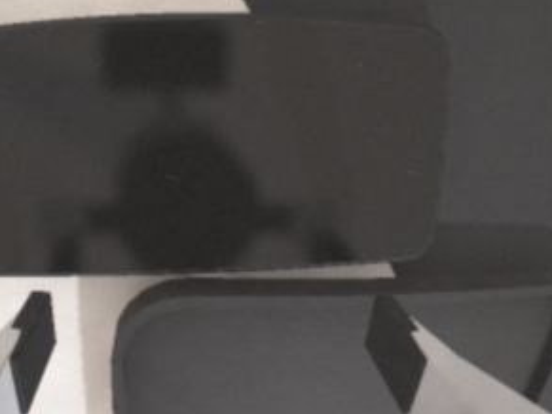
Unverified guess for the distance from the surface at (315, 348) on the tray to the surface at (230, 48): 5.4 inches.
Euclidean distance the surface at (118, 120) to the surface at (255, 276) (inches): 2.4
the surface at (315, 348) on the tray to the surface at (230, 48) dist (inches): 3.7
